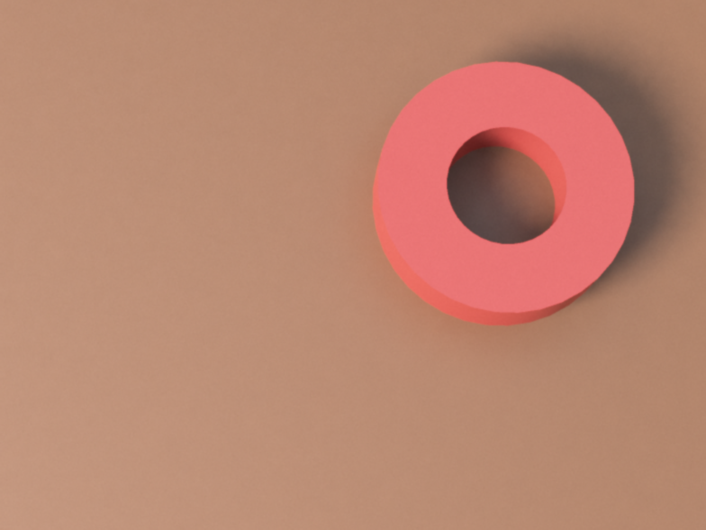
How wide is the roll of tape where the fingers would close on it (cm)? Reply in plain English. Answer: Around 6.7 cm across.
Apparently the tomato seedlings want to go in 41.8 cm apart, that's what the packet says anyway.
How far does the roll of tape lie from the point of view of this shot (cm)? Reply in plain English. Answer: The camera is 50.6 cm from the roll of tape.
